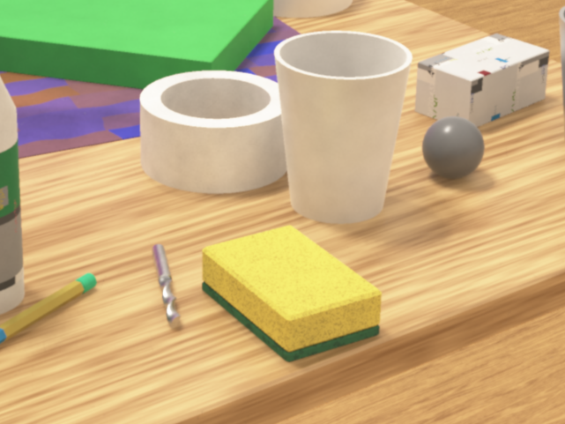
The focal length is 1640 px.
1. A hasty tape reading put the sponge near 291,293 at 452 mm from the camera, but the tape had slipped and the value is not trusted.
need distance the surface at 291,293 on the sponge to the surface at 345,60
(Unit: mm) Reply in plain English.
From the surface at 291,293 on the sponge to the surface at 345,60 it is 226 mm.
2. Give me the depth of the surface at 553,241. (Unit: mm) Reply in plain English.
The distance from the camera to the surface at 553,241 is 1043 mm.
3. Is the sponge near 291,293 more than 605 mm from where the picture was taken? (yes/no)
Yes.
